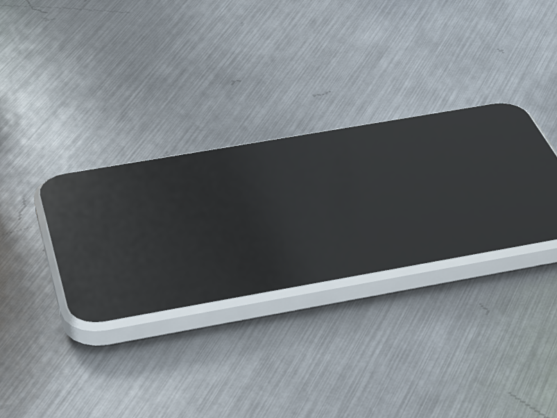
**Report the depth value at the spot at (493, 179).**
54 cm

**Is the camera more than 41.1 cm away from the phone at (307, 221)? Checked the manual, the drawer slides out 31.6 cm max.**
yes

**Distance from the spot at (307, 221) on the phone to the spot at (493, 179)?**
5.9 cm

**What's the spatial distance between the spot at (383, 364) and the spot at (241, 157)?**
9.7 cm

